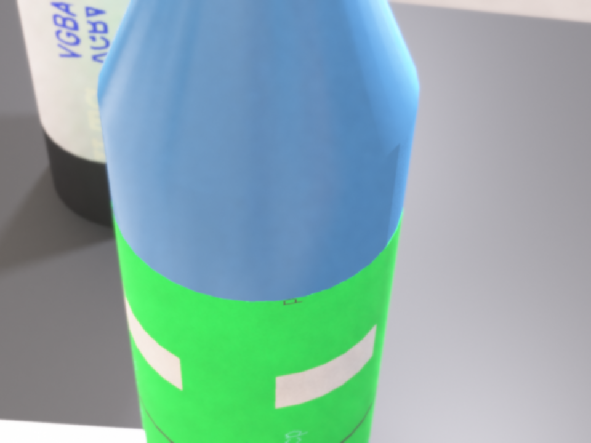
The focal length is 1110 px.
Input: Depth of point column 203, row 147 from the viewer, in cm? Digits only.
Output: 23.4
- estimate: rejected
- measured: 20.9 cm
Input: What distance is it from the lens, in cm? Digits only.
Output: 20.9
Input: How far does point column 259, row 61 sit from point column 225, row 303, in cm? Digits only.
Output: 5.9
